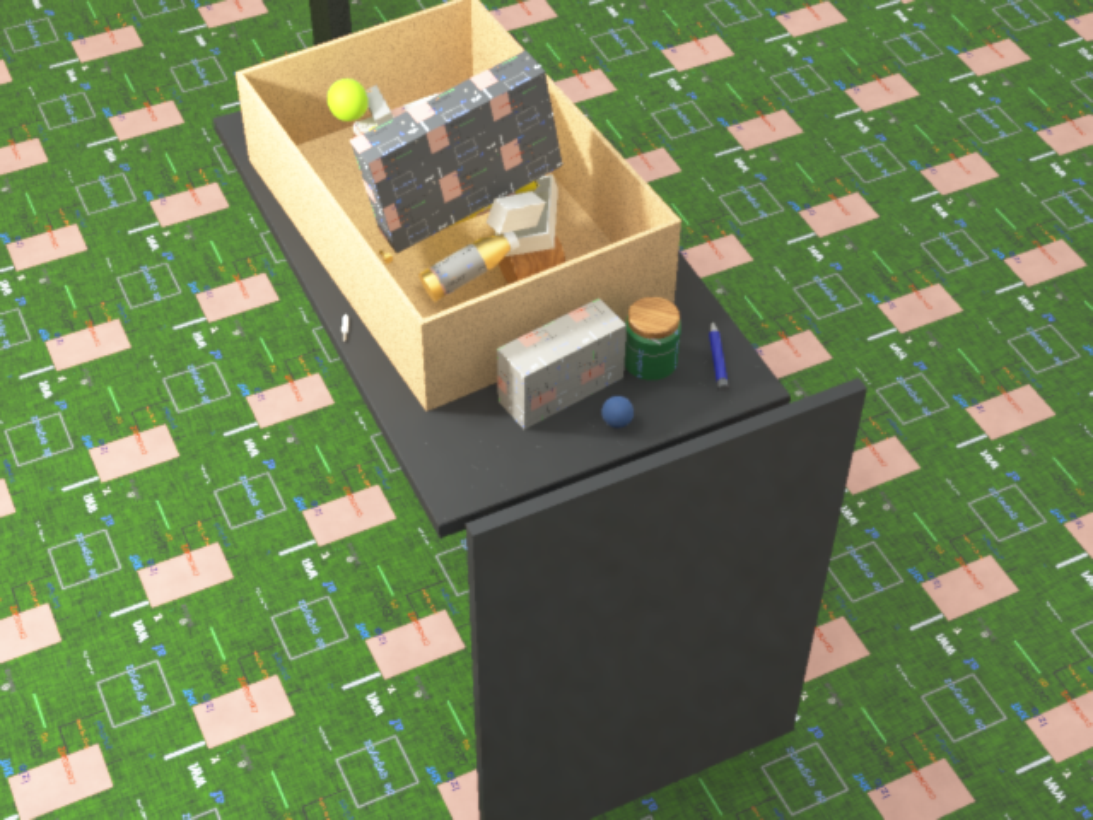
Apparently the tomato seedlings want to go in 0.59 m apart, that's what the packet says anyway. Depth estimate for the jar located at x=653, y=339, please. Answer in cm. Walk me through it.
True span ~ 7.2 cm
Edges: (625, 339), (678, 339)
Span in the image = 678 - 625 = 53 px
Focal length ~ 1750 px
Depth = focal length * true span / span in the image = 1750 * 7.2 / 53 = 237.7 cm
